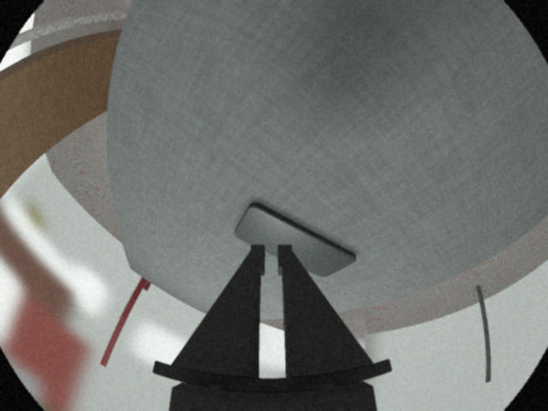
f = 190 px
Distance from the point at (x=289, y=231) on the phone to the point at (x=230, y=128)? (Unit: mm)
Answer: about 124 mm
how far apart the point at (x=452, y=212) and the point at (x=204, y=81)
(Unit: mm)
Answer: about 270 mm
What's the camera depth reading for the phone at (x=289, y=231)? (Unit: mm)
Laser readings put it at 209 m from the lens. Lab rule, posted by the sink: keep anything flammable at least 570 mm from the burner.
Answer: It looks closer to 209 mm, so I'd double-check that 209 m.
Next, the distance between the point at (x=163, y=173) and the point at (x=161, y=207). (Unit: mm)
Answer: about 78 mm
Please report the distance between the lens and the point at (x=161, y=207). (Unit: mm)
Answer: about 262 mm
